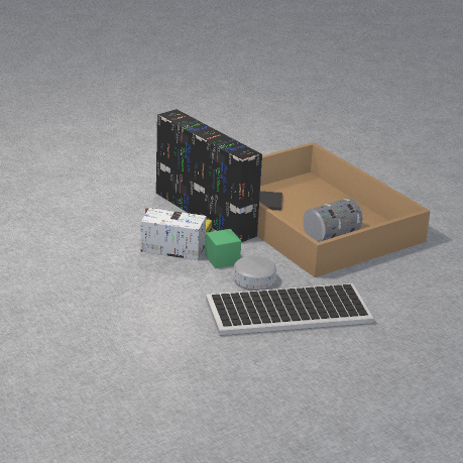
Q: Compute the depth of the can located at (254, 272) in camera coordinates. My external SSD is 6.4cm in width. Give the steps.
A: Actual size ≈ 8.2 cm
Opposite edges: (234, 273), (275, 273)
Size in pixels = 275 - 234 = 41 px
Focal length ≈ 1230 px
Depth = focal length × actual size / size in pixels = 1230 × 8.2 / 41 = 246.0 cm
